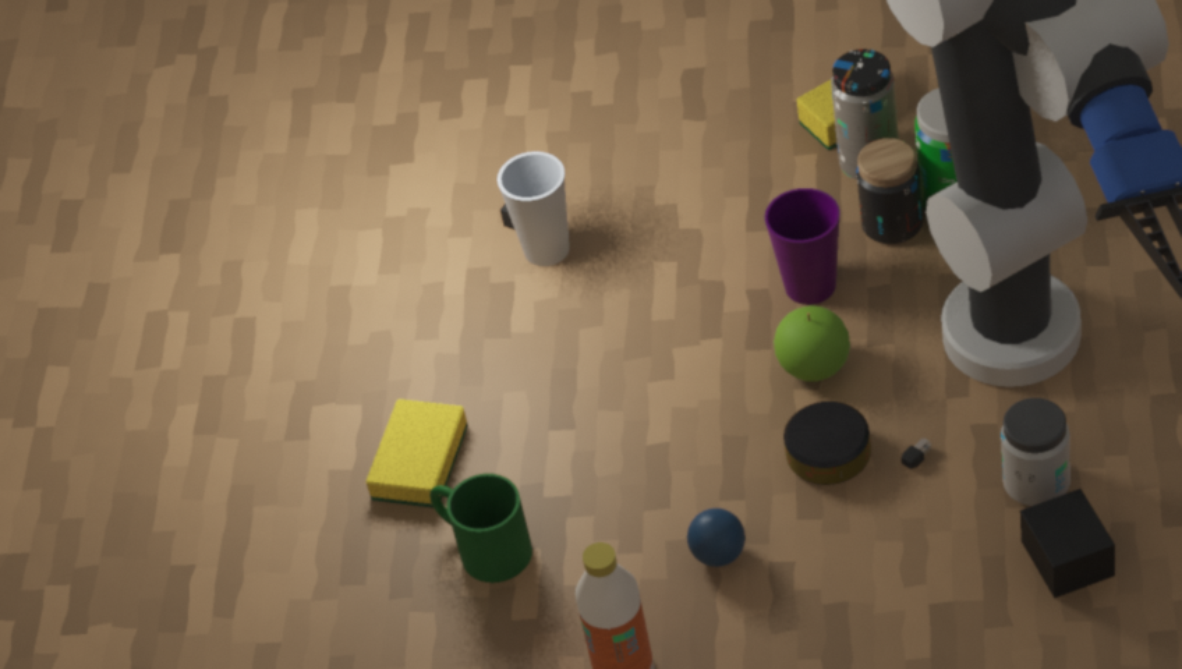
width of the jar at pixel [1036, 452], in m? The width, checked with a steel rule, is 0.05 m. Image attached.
0.05 m

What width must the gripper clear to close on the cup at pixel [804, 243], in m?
0.05 m

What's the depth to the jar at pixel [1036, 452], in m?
2.19 m

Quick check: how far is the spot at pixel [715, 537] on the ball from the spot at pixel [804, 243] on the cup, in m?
0.27 m

